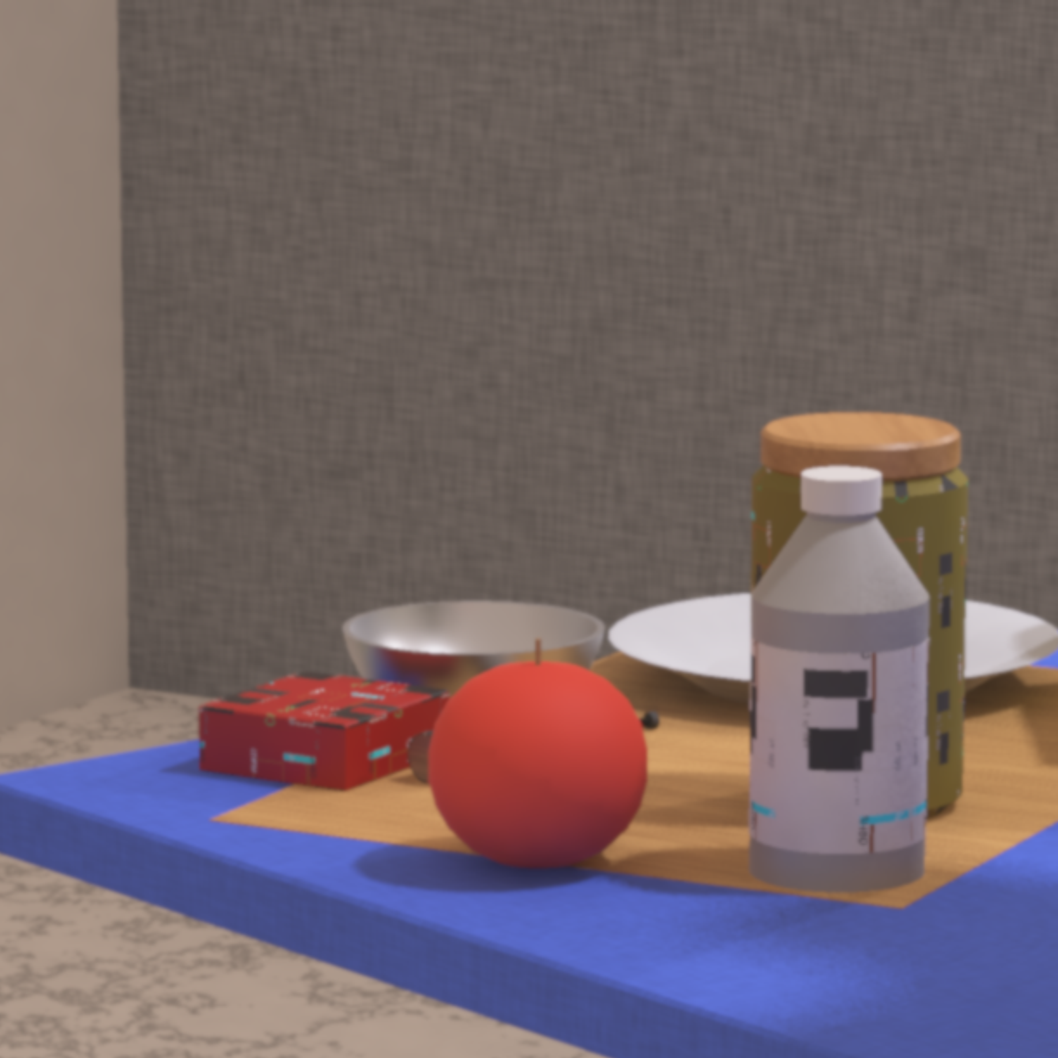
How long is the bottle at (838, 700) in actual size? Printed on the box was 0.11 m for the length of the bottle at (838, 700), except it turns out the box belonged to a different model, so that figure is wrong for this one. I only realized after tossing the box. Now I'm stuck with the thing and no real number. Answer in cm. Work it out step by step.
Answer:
Distance ≈ 203.0 cm
Opposite edges: (836, 891), (841, 468)
Size in pixels = √((841 − 836)² + (891 − 468)²) = 423 px
Focal length ≈ 5420 px
Actual size = distance × size in pixels / focal length = 203.0 × 423 / 5420 = 15.8 cm
